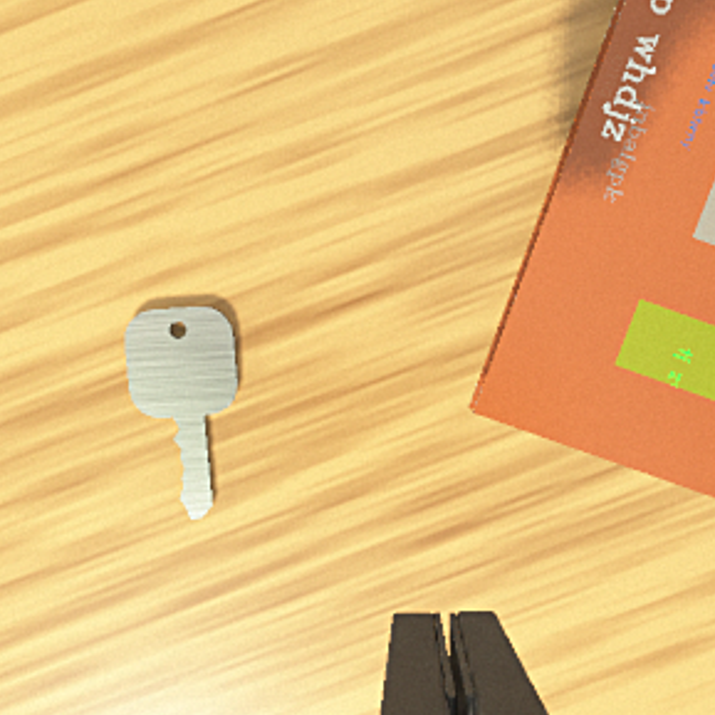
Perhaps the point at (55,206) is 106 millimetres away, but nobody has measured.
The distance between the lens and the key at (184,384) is 210 millimetres.
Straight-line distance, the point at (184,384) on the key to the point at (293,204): 49 millimetres.
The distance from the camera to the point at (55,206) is 211 millimetres.
